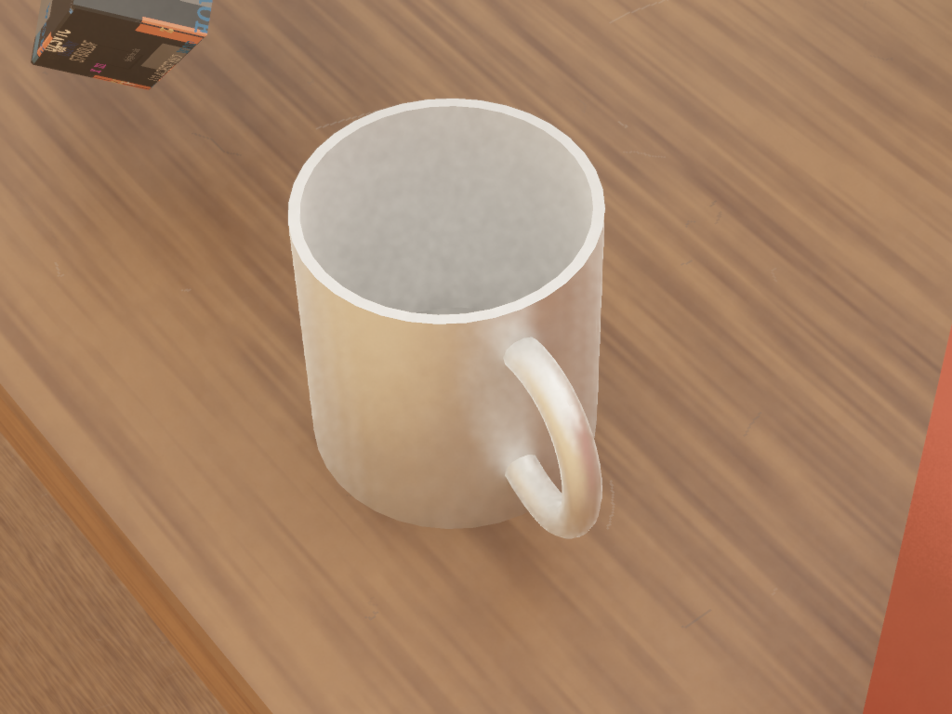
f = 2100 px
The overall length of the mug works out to 0.116 m.
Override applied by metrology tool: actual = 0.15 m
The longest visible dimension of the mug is 0.15 m.
